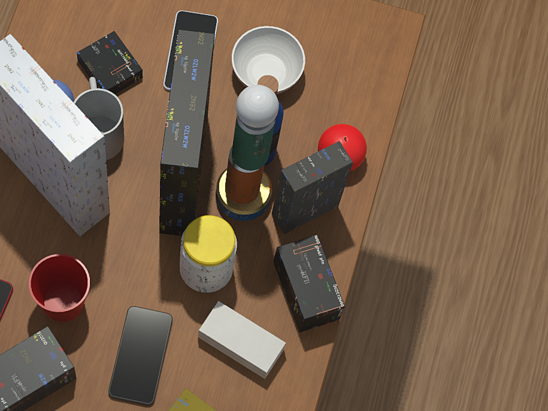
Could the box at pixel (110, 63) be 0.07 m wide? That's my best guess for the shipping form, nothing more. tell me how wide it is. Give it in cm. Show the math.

Depth ≈ 227.9 cm
Endpoints: (93, 76), (129, 51)
Size in pixels = √((129 − 93)² + (76 − 51)²) = 44 px
Focal length ≈ 1460 px
Actual size = depth × size in pixels ÷ focal length = 227.9 × 44 ÷ 1460 = 6.9 cm
